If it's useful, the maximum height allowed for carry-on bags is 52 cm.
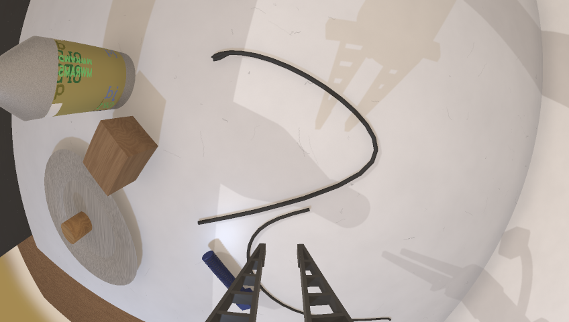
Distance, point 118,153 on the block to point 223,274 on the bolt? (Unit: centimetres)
15.9 centimeters

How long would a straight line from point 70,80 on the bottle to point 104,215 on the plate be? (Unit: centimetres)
19.4 centimeters

